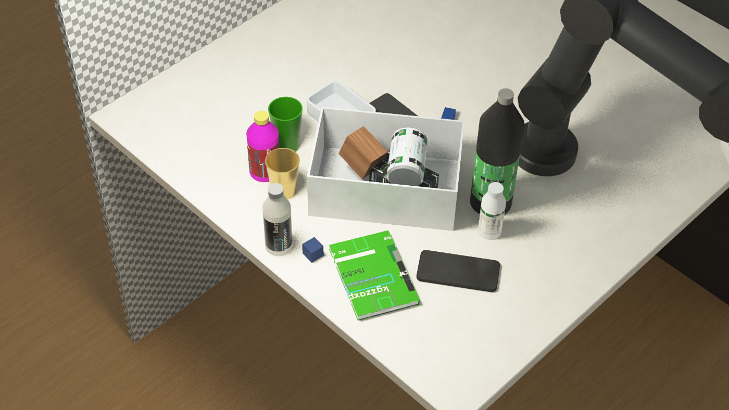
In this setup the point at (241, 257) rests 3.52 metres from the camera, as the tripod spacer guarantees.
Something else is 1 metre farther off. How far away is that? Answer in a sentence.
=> Going by the figure you gave, it's 4.52 metres.
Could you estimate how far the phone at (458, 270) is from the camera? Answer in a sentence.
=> The distance from the camera to the phone at (458, 270) is 2.43 metres.
